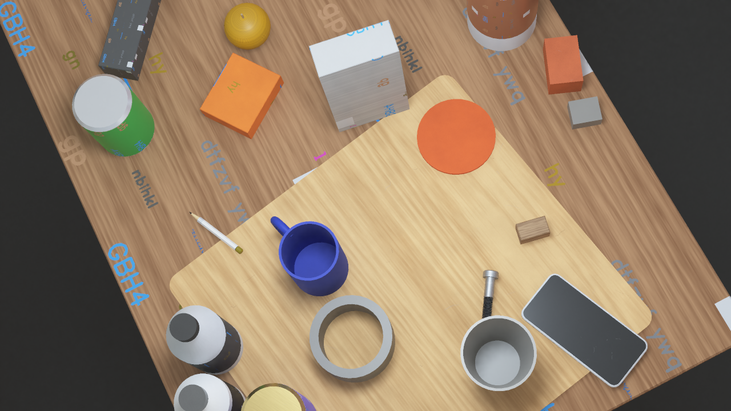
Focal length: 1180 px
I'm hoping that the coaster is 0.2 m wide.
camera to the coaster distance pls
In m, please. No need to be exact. Maybe 1.5 m.
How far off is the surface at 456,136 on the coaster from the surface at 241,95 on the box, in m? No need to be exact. approx 0.3 m
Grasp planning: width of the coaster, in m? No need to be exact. My estimate is 0.1 m.
